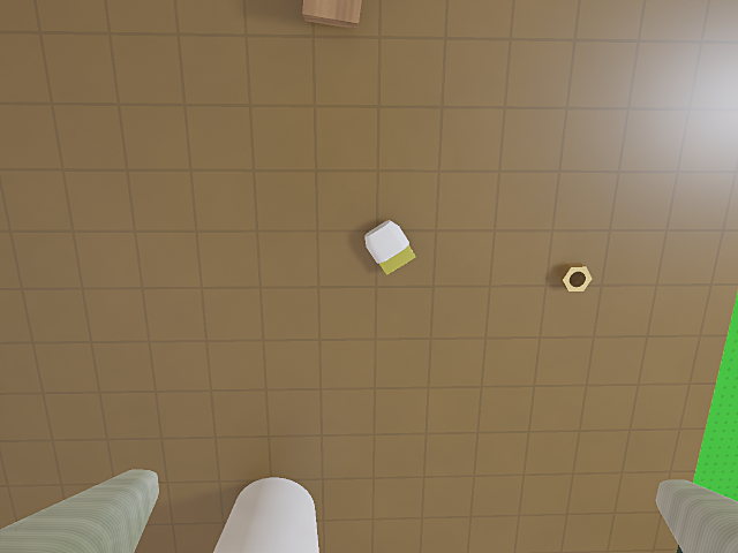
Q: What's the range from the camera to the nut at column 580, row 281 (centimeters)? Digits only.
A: 34.9
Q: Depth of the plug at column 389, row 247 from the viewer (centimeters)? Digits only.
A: 32.8
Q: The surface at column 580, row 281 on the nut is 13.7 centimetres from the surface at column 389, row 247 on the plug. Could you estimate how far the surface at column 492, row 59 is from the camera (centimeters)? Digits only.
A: 33.8
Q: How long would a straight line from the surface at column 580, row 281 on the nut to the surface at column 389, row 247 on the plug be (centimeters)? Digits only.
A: 13.7
